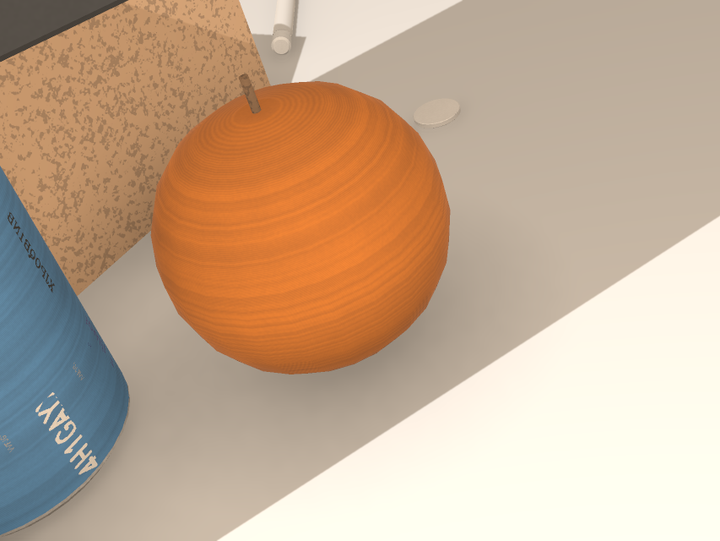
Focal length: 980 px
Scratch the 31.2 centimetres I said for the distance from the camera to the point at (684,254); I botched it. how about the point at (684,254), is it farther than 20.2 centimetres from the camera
Yes.
